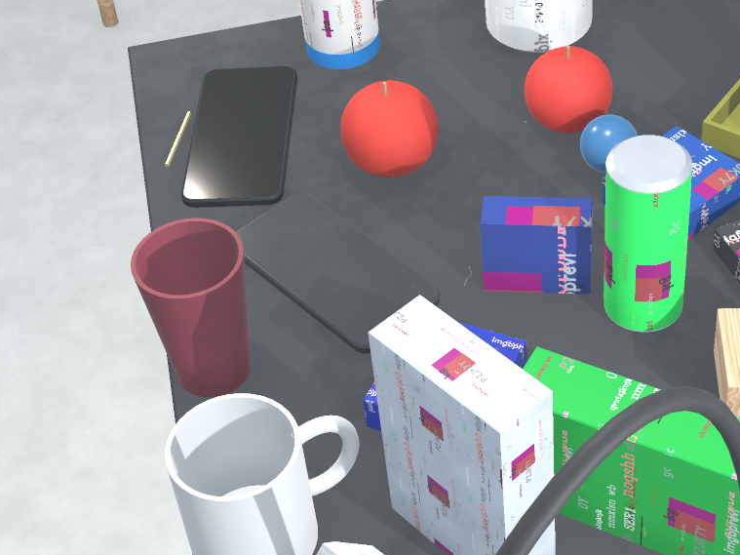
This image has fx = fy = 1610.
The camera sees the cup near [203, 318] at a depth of 100 centimeters.
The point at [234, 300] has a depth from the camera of 101 centimeters.
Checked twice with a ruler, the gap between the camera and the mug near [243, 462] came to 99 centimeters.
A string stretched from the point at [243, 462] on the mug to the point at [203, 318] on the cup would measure 9 centimeters.
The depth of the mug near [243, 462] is 99 centimeters.
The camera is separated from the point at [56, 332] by 239 centimeters.
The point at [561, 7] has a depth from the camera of 125 centimeters.
